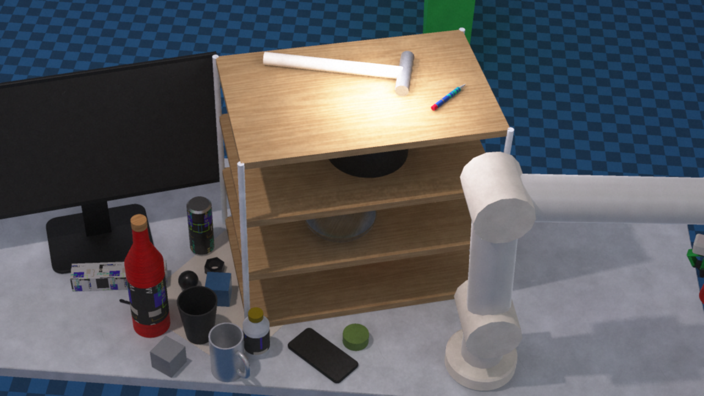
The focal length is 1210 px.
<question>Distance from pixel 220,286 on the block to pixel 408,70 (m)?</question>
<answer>0.6 m</answer>
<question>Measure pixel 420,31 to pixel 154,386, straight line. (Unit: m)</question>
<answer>2.67 m</answer>
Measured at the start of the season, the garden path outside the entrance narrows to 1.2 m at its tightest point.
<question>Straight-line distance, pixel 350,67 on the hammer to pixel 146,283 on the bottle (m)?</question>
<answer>0.58 m</answer>
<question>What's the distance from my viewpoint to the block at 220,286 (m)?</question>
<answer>2.5 m</answer>
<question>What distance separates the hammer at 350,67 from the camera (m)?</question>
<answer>2.34 m</answer>
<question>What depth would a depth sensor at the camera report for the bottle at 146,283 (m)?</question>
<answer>2.35 m</answer>
